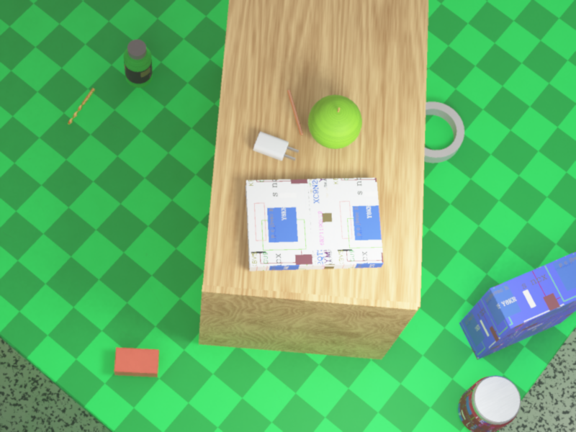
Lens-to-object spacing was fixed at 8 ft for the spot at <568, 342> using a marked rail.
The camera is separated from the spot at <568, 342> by 8 ft.
